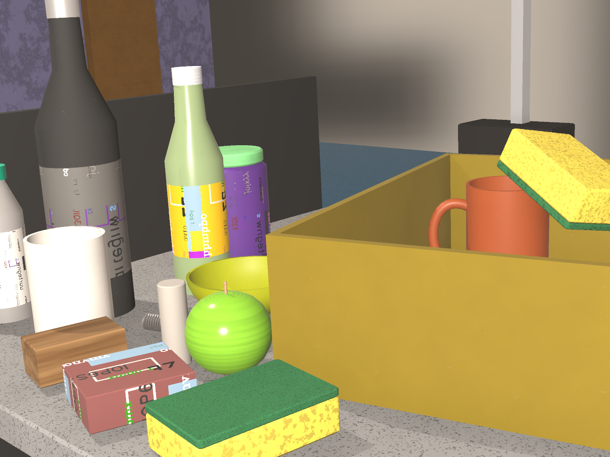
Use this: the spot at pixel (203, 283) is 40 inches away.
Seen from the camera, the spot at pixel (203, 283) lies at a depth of 40 inches.
